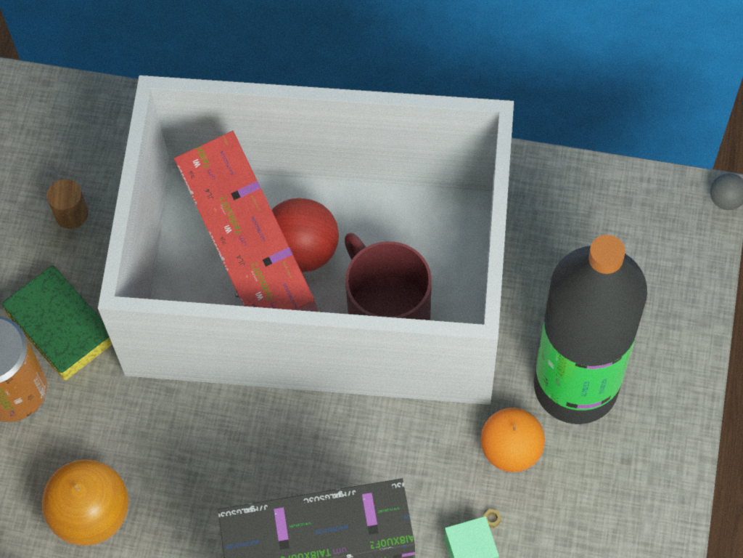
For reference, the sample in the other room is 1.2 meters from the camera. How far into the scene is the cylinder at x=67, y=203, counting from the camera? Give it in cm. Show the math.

Physical span ≈ 5.6 cm
Opposite edges: (58, 180), (76, 228)
Span in the image = √((76 - 58)² + (228 - 180)²) = 51 px
Focal length ≈ 1700 px
Distance = focal length · physical span / span in the image = 1700 · 5.6 / 51 = 186.7 cm
